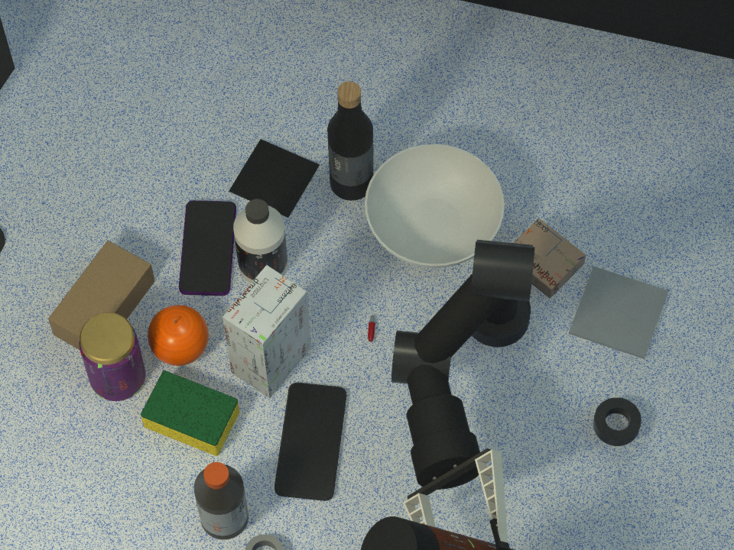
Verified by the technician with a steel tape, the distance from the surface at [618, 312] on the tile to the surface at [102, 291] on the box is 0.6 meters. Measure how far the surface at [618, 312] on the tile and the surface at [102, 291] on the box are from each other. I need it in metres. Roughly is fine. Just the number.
0.6
